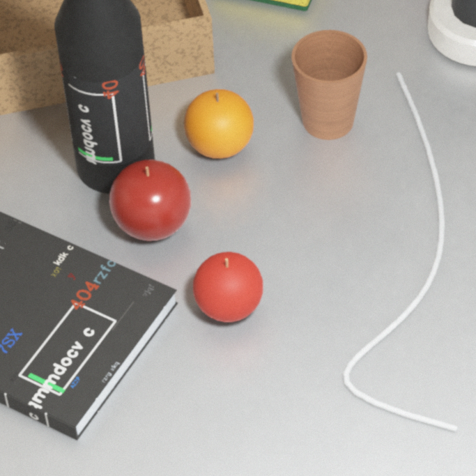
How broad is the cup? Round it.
6 cm.

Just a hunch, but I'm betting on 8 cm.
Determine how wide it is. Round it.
6 cm.

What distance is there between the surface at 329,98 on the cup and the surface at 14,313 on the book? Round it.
36 cm.

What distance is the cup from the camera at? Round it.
157 cm.

